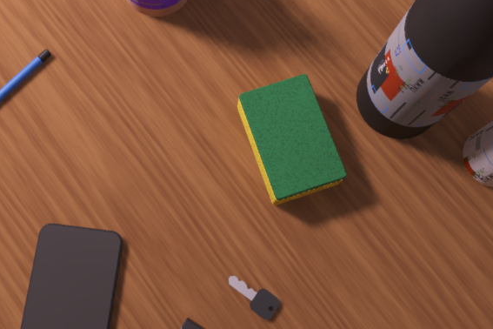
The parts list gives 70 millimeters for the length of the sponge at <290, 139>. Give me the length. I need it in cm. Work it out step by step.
Actual size ≈ 7.0 cm, as given
No estimate is needed, so the answer is 7.0 cm.
